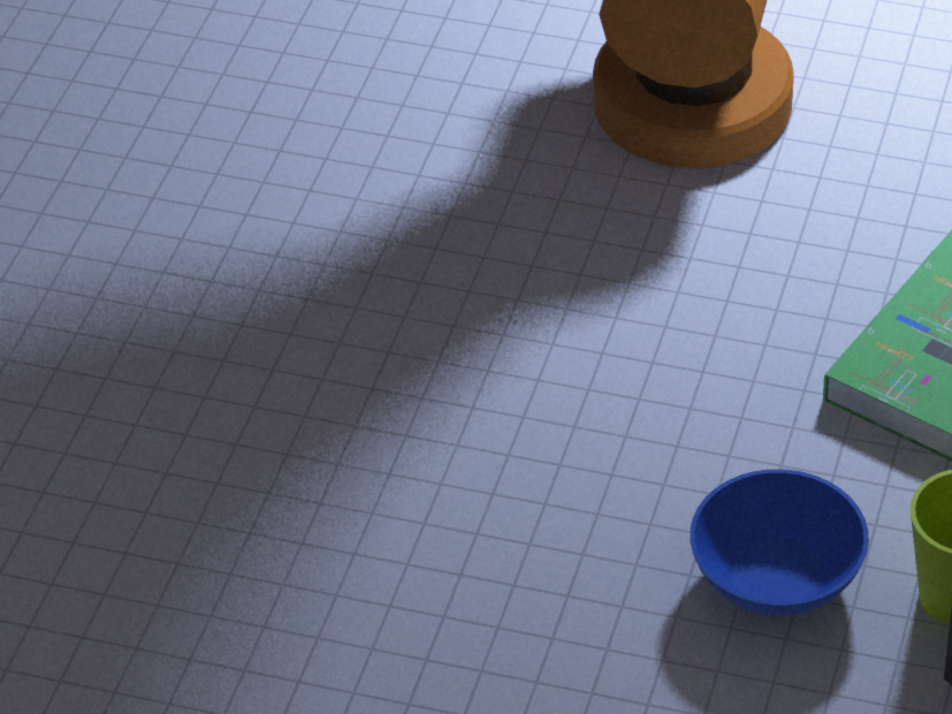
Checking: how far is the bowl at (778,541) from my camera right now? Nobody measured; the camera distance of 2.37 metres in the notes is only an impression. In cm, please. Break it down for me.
Physical size ≈ 10.7 cm
Edges: (690, 542), (868, 542)
Size in pixels = 868 − 690 = 178 px
Focal length ≈ 2830 px
Distance = focal length × physical size / size in pixels = 2830 × 10.7 / 178 = 170.1 cm
